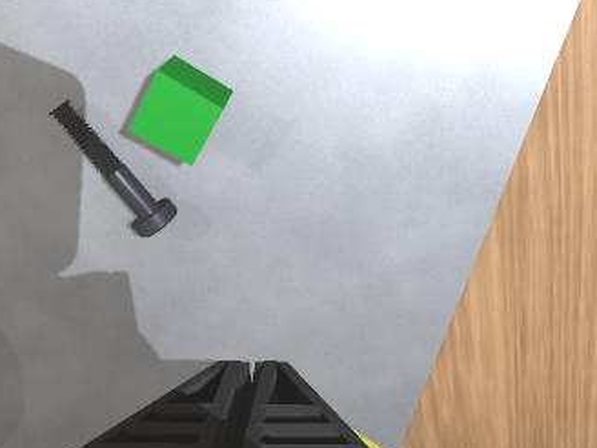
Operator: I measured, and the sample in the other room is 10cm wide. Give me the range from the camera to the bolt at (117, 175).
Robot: About 19.8cm from the camera.
